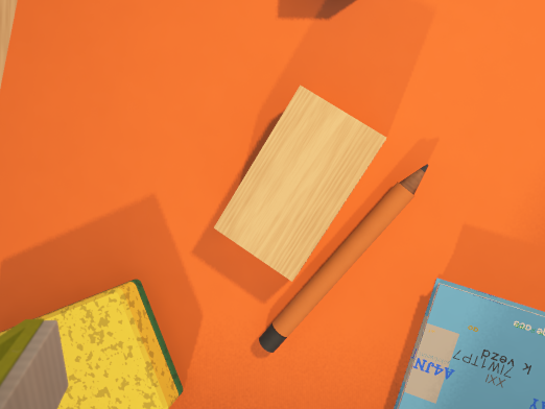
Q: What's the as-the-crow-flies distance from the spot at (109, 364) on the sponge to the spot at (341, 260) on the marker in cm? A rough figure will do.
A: about 14 cm
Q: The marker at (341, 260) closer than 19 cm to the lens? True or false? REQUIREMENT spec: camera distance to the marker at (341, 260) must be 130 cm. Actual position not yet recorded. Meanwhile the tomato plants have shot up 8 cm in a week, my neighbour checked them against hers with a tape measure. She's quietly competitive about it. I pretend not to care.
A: false
